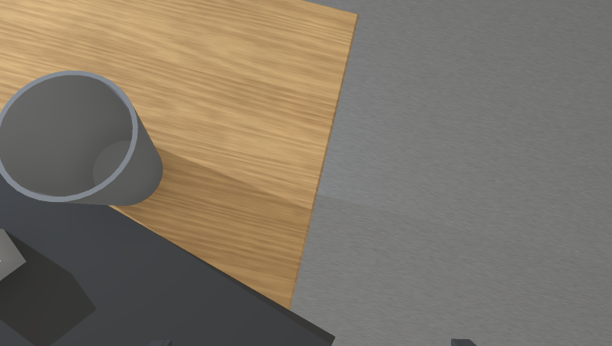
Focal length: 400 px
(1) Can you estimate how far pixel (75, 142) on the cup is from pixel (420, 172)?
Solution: 85.1cm
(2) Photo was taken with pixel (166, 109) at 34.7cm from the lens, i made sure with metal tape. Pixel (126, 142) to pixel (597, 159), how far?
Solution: 119.3cm
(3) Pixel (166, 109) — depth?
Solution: 34.7cm
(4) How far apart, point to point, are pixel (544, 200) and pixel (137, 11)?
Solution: 104.7cm
